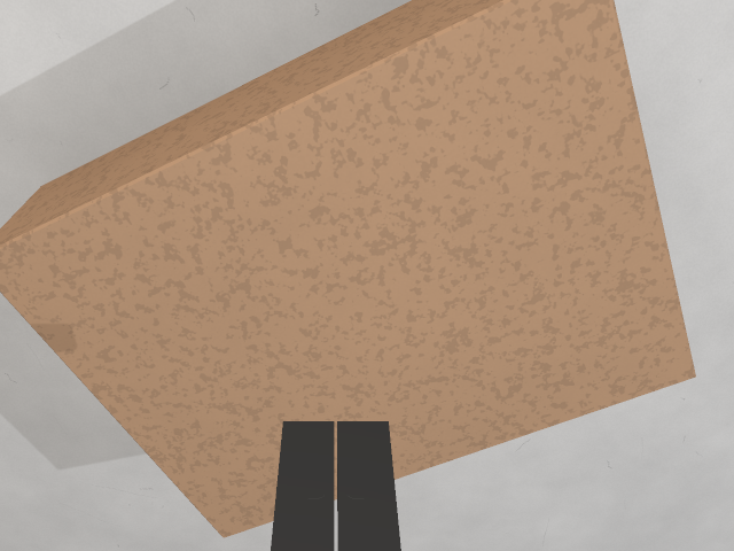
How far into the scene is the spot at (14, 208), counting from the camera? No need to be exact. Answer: 9 inches
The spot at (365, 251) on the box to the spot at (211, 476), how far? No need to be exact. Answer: 4 inches
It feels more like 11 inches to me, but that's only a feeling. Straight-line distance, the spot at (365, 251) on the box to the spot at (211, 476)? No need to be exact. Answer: 4 inches
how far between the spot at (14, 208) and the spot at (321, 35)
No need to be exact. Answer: 5 inches
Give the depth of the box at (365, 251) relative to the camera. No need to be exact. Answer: 7 inches
